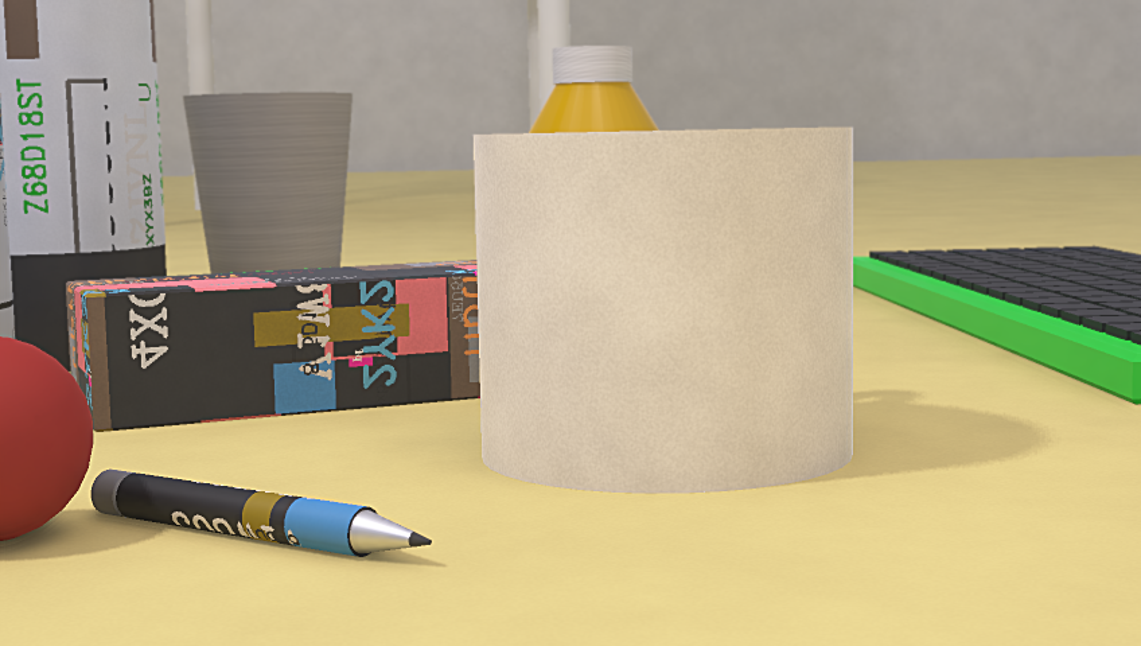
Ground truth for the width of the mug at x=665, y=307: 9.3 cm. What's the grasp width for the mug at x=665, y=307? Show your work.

Actual size = 9.3 cm (given)
Answer: 9.3 cm
